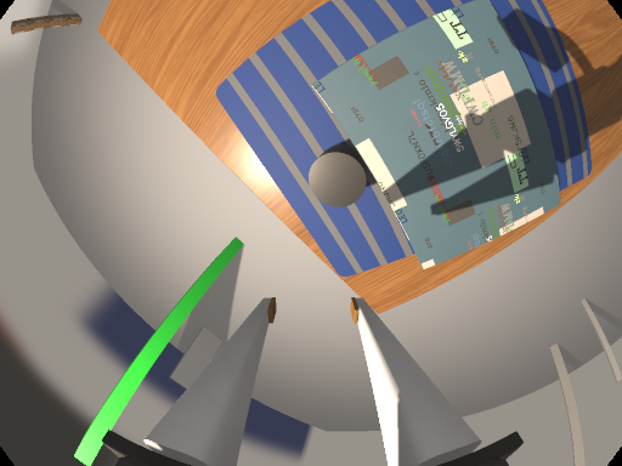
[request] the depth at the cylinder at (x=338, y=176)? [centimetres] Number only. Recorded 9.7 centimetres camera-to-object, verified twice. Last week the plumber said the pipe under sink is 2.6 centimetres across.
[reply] 9.7
